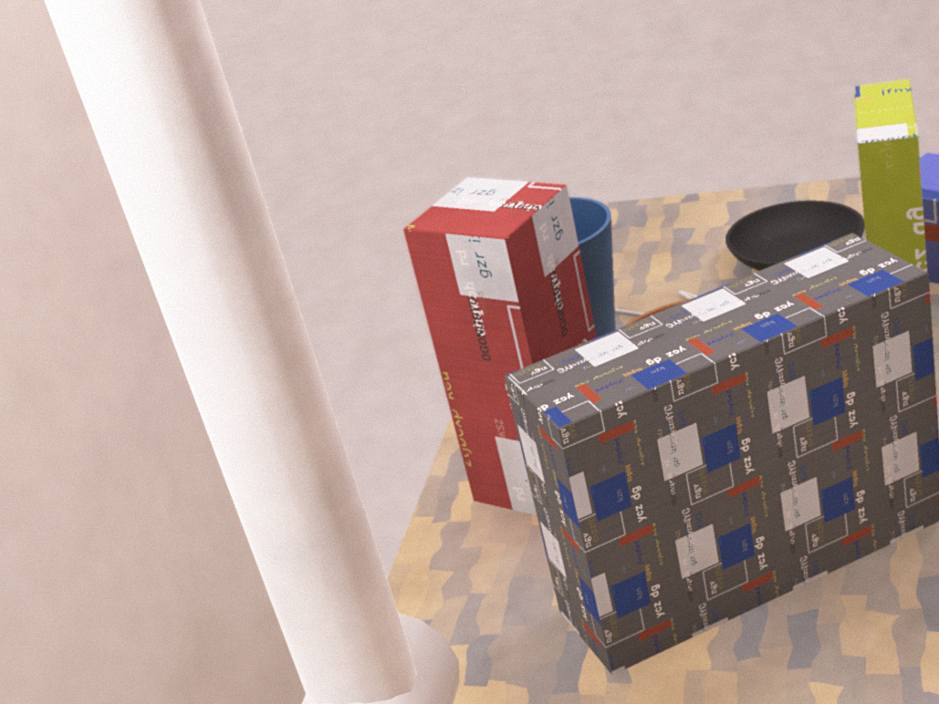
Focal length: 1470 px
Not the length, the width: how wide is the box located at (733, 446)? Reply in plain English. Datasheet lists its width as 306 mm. 306 mm wide.
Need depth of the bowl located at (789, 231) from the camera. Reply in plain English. The depth is 1564 mm.
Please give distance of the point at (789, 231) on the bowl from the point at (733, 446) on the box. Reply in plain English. Straight line: 605 mm.
